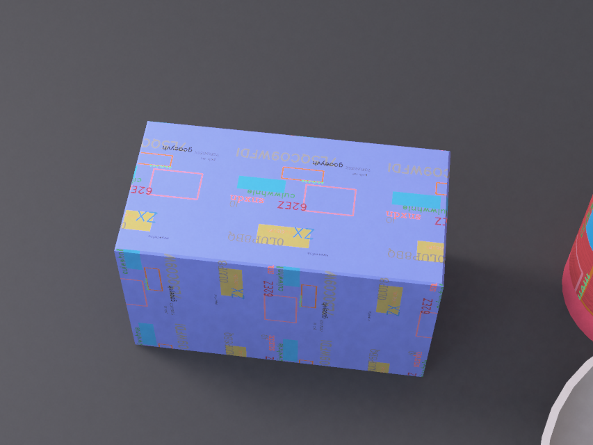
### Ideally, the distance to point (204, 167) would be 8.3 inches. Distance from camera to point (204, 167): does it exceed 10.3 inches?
Yep.

